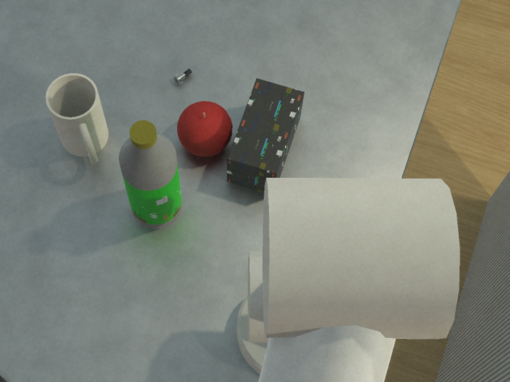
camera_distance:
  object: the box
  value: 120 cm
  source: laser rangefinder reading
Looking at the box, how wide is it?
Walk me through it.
Depth ≈ 120.0 cm (given)
Edges: (238, 127), (290, 144)
Apparent size = √((290 − 238)² + (144 − 127)²) = 55 px
Focal length ≈ 900 px
Physical size = depth × apparent size ÷ focal length = 120.0 × 55 ÷ 900 = 7.3 cm
